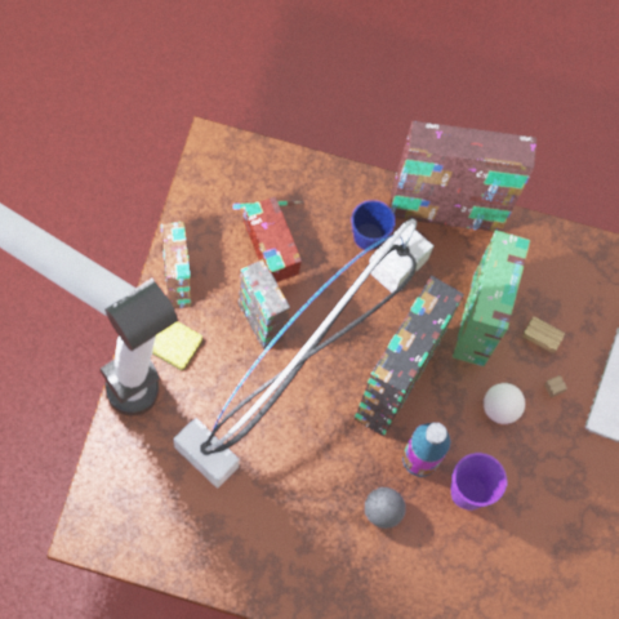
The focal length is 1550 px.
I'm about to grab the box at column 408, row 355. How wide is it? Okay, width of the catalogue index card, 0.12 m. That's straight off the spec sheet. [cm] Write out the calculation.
Depth ≈ 234.0 cm
Edge pixels: (389, 345), (425, 366)
Apparent size = √((425 - 389)² + (366 - 345)²) = 42 px
Real size = depth × apparent size / focal length = 234.0 × 42 / 1550 = 6.3 cm
